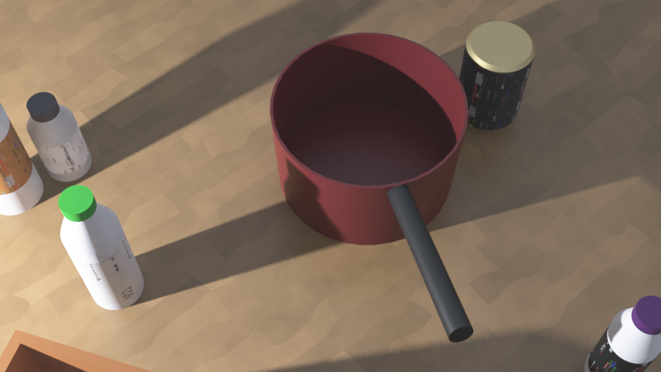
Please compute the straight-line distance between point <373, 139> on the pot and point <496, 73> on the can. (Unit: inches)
6.3 in
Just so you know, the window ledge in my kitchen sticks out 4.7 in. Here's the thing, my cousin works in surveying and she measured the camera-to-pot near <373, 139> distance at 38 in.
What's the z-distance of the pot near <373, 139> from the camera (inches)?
38 in
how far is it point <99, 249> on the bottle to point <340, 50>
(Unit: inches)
13.4 in
